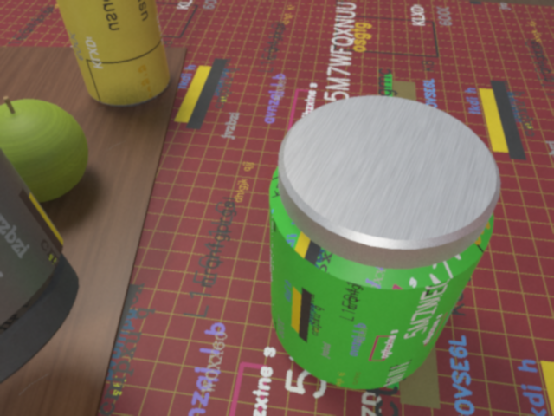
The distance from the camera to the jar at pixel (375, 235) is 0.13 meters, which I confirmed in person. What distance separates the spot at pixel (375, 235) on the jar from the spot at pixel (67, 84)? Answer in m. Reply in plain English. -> Straight line: 0.288 meters.
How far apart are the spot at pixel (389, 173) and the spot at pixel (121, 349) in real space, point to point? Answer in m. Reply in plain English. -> I get 0.141 meters.
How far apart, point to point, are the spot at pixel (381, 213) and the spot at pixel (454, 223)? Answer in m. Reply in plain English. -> It comes to 0.02 meters.
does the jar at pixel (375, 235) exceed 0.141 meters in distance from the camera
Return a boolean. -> False
